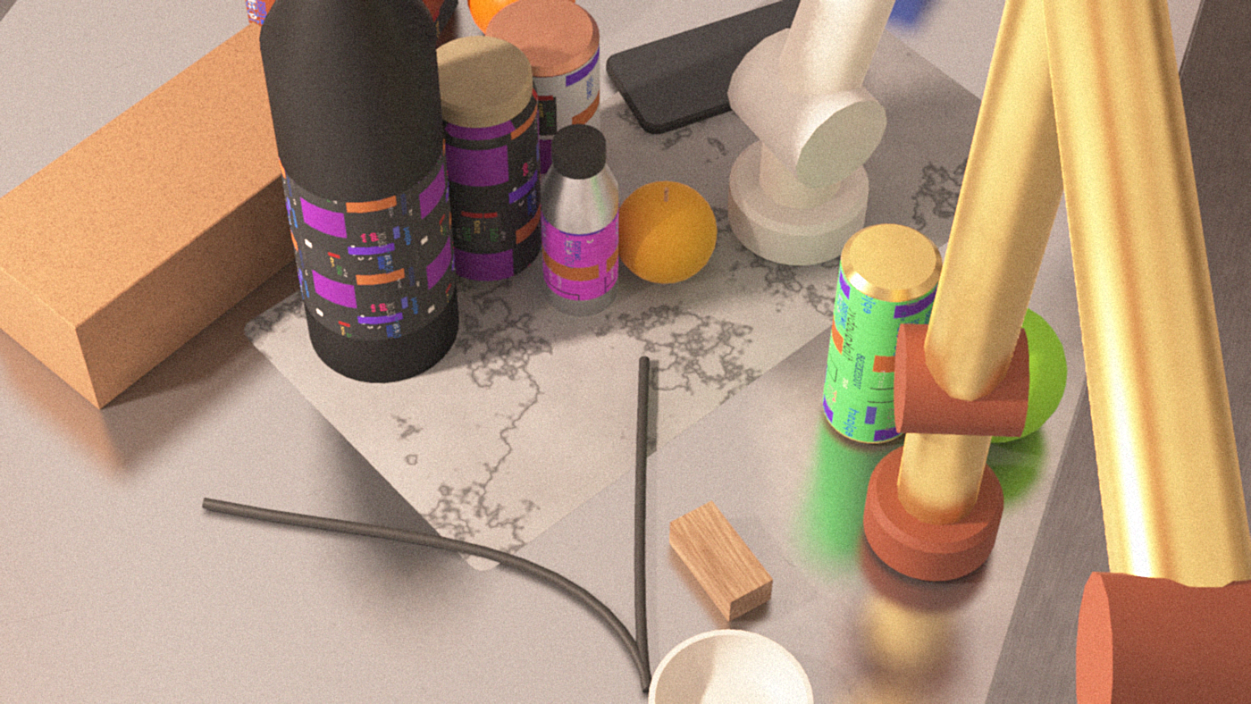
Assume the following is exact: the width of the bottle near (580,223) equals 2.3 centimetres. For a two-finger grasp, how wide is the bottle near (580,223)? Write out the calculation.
Physical size = 2.3 cm (from the question)
Answer: 2.3 cm
